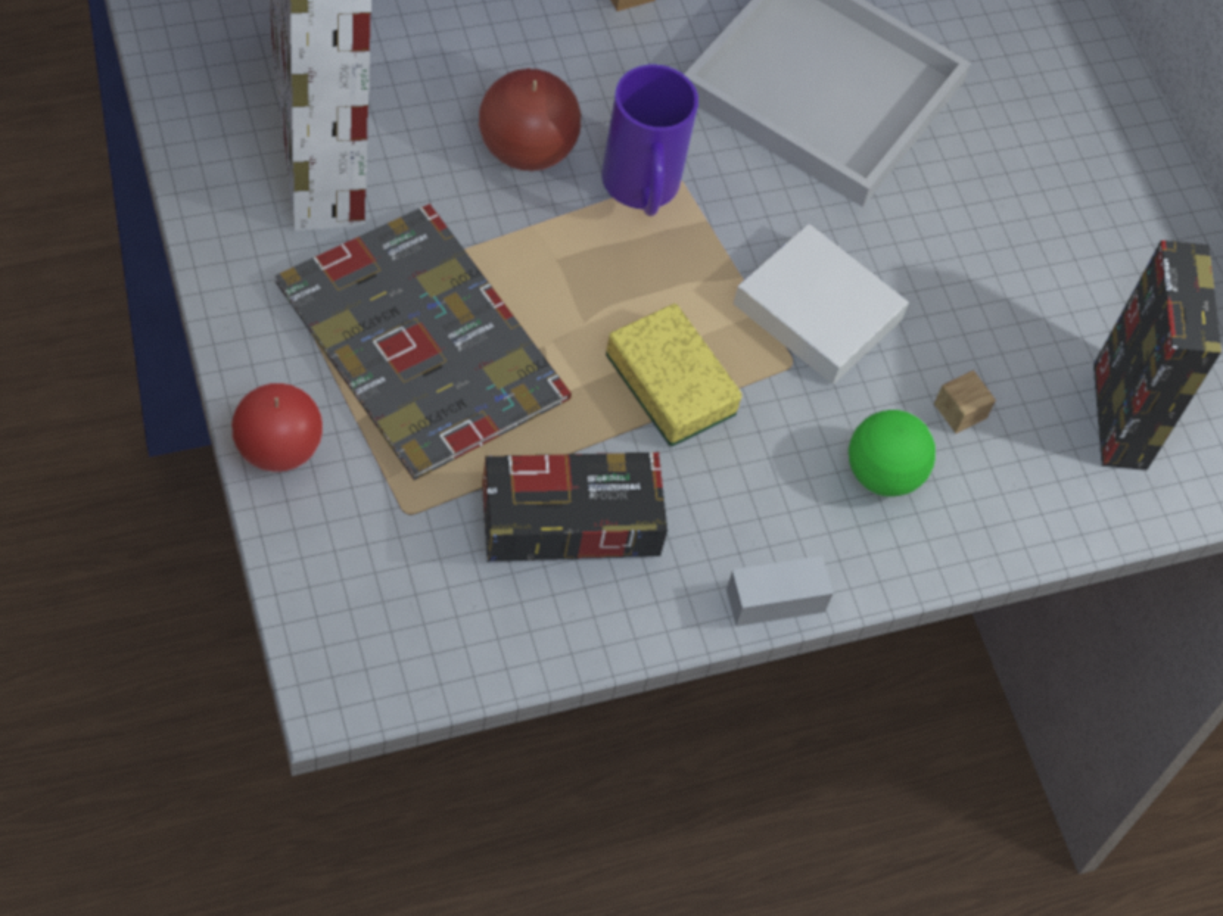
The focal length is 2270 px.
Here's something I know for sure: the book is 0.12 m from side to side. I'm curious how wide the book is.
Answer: 0.12 m
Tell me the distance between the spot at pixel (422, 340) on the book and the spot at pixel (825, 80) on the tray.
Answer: 0.38 m
